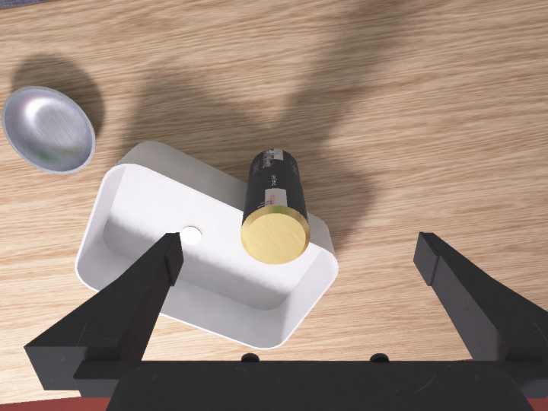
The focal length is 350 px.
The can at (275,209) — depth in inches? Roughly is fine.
roughly 10 inches
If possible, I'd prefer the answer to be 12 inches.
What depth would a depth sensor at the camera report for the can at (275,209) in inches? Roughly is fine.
roughly 10 inches
